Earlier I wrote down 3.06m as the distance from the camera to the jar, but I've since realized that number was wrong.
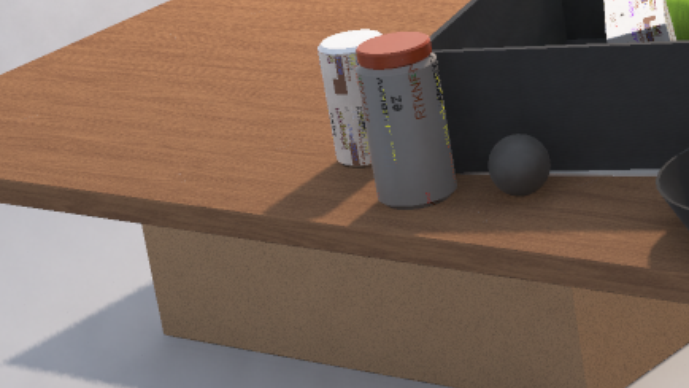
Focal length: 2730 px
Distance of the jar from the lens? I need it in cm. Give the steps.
Real size ≈ 16.0 cm
Edge pixels: (391, 34), (420, 207)
Size in the image = √((420 − 391)² + (207 − 34)²) = 175 px
Depth = focal length × real size ÷ size in the image = 2730 × 16.0 ÷ 175 = 249.6 cm
